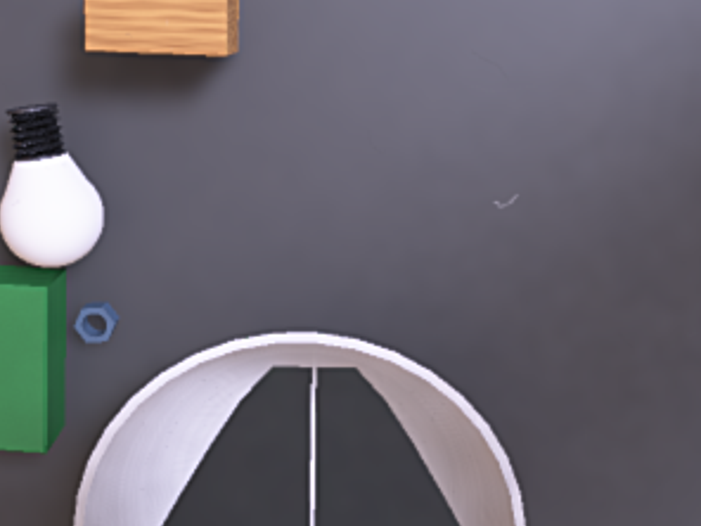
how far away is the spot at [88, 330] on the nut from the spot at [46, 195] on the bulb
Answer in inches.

2.4 inches

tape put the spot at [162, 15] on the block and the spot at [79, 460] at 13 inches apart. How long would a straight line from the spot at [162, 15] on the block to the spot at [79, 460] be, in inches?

13 inches

